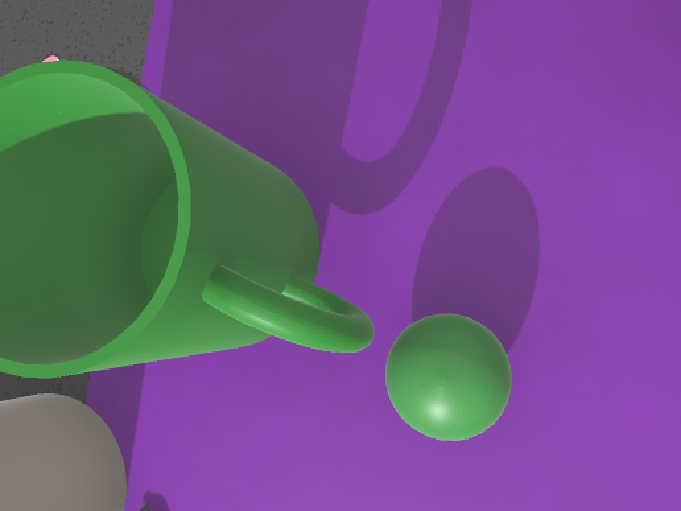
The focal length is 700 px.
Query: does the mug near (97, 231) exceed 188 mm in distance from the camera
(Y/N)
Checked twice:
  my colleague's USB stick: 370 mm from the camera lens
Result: Y
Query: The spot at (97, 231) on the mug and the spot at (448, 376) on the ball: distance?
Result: 130 mm
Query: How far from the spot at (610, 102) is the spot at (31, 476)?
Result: 228 mm
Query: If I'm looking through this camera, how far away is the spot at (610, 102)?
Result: 239 mm
